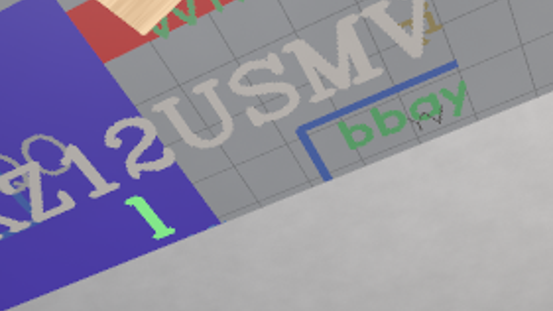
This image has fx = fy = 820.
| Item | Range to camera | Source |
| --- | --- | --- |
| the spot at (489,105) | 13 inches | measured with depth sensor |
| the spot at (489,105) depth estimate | 13 inches |
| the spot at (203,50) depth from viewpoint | 11.6 inches |
